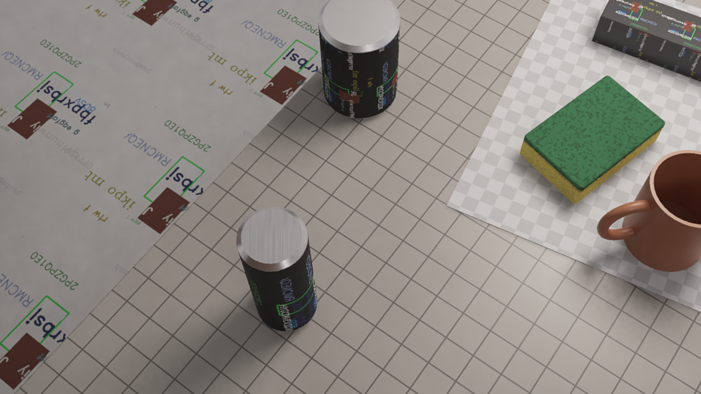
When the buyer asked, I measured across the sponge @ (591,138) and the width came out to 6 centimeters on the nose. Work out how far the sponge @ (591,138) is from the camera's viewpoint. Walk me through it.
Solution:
Physical size ≈ 6.0 cm (from the question)
Edges: (566, 105), (618, 170)
Size in pixels = √((618 - 566)² + (170 - 105)²) = 83 px
Focal length ≈ 810 px
Depth = focal length · physical size / size in pixels = 810 · 6.0 / 83 = 58.6 cm
